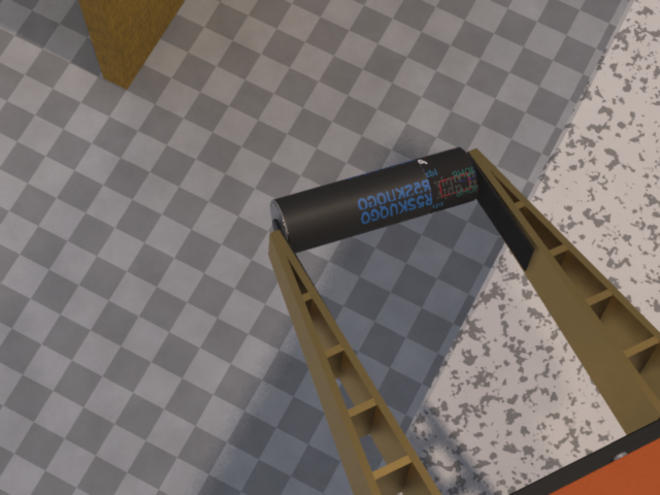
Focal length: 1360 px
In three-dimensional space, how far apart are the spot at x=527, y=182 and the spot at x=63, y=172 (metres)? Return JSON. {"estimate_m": 0.52}
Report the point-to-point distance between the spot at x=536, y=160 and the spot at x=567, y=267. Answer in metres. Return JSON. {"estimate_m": 1.12}
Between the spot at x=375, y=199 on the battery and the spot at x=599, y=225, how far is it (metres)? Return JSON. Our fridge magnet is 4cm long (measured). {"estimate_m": 0.177}
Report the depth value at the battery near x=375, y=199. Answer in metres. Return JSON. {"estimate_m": 0.427}
